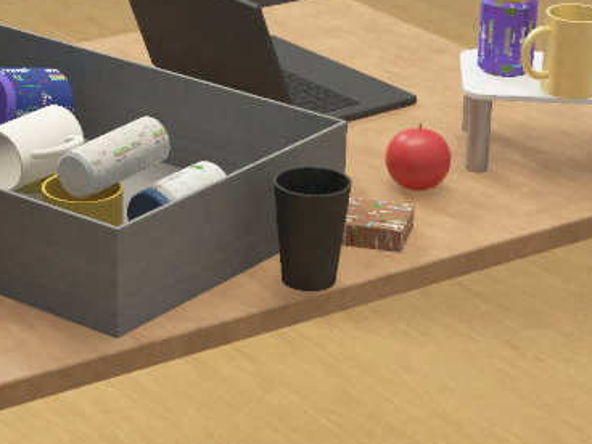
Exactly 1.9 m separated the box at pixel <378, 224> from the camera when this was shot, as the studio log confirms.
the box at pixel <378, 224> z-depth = 1.9 m
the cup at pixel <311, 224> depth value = 1.8 m
